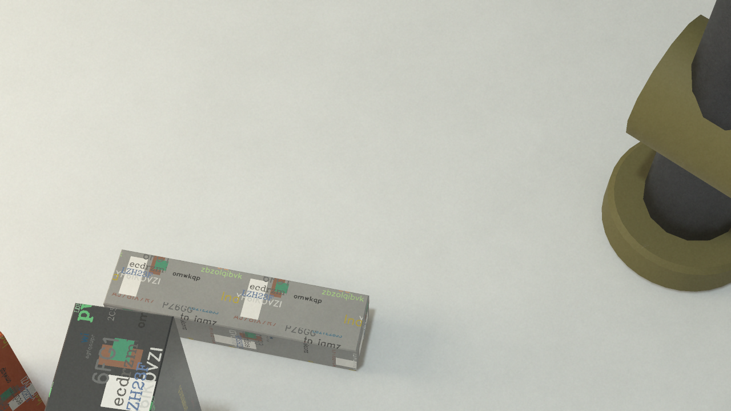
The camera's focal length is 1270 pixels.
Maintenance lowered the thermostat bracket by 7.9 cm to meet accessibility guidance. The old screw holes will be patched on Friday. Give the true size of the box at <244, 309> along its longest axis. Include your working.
Distance from the camera ≈ 89.7 cm
Edge pixels: (110, 284), (364, 333)
Size in pixels = √((364 − 110)² + (333 − 284)²) = 259 px
Real size = distance from the camera × size in pixels / focal length = 89.7 × 259 / 1270 = 18.3 cm
